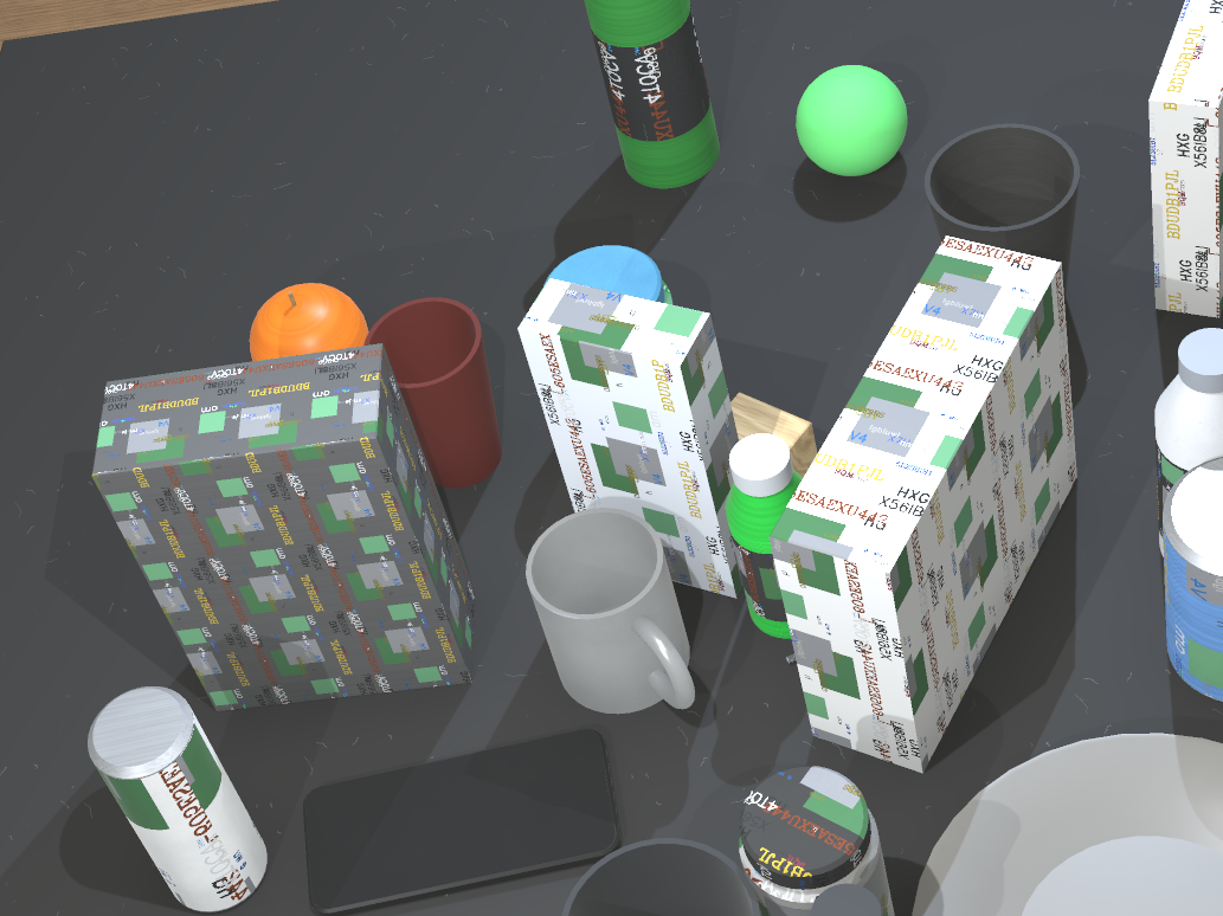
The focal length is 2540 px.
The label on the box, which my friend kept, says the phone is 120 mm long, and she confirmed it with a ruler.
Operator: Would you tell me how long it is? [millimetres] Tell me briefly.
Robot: It's 120 mm long.
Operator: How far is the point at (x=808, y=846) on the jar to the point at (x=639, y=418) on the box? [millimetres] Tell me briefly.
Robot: I get 185 mm.
